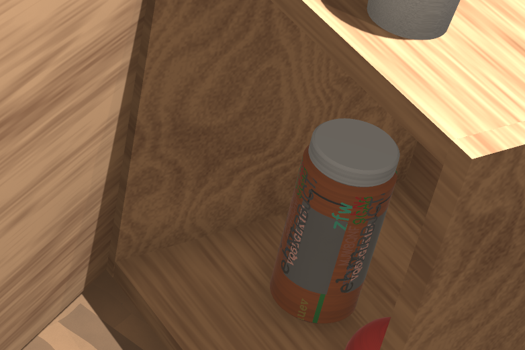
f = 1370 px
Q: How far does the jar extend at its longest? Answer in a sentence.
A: It's 158 millimetres long.
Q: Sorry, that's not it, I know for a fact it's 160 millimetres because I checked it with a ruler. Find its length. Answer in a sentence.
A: You said it's 160 millimetres.
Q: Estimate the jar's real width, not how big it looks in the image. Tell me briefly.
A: 68 millimetres
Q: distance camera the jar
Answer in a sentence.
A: It's 988 millimetres away.
